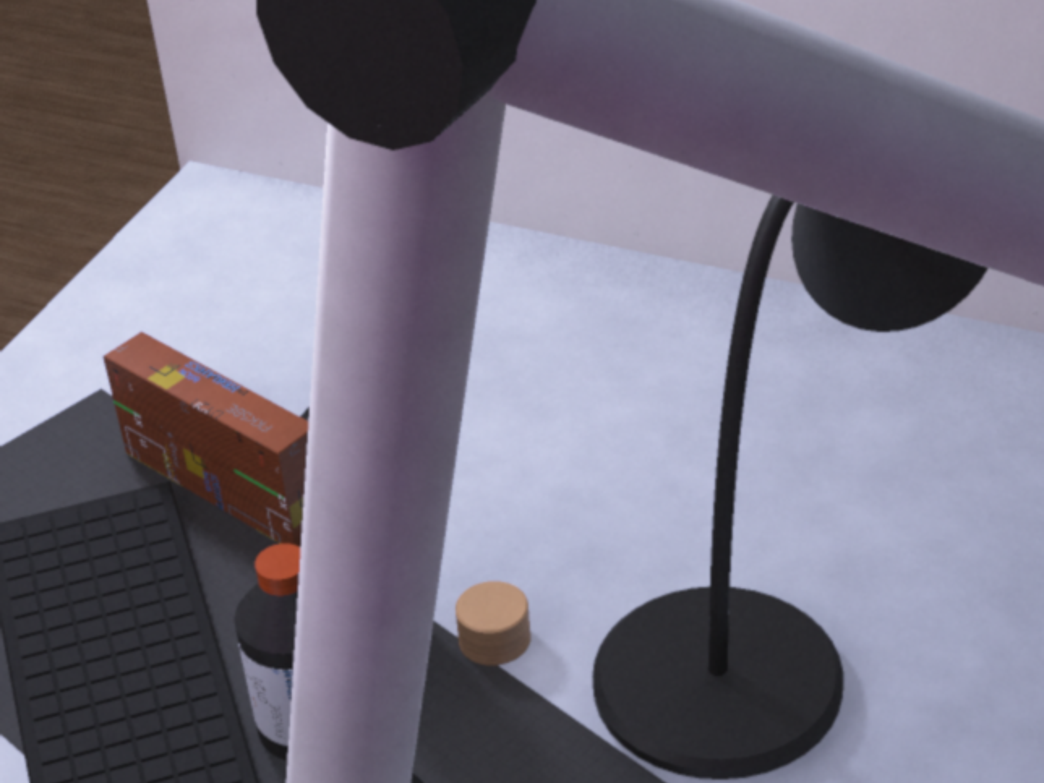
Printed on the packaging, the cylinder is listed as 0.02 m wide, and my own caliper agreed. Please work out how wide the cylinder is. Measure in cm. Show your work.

Real size ~ 2.0 cm (your figure)
No estimate is needed, so the answer is 2.0 cm.
